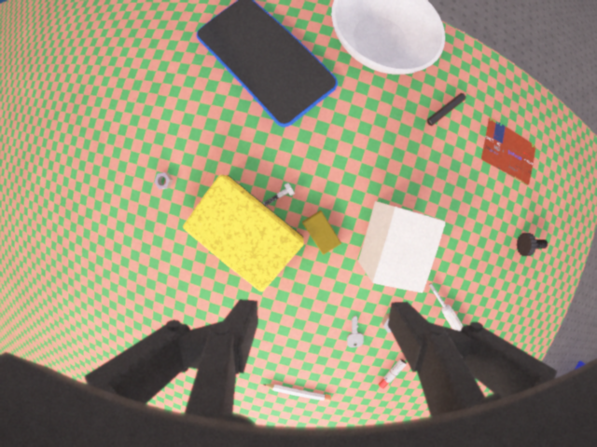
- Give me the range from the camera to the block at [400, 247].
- 210 mm
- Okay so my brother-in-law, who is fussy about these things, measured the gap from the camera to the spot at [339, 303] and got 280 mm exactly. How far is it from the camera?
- 280 mm
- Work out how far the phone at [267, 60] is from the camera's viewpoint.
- 237 mm
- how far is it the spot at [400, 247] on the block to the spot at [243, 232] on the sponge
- 135 mm
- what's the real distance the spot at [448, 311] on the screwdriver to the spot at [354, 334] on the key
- 109 mm
